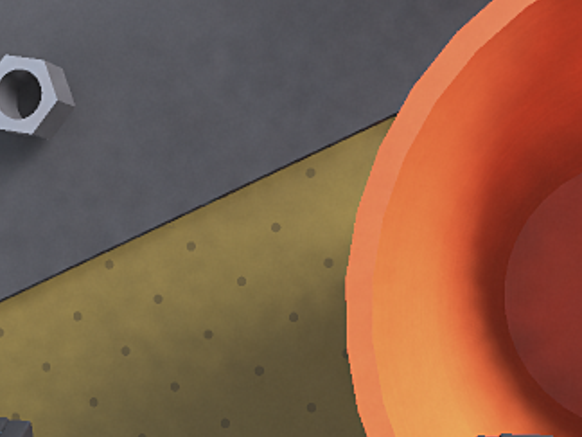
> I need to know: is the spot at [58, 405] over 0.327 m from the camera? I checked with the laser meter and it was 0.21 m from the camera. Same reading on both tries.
no
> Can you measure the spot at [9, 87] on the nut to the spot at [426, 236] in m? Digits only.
0.124
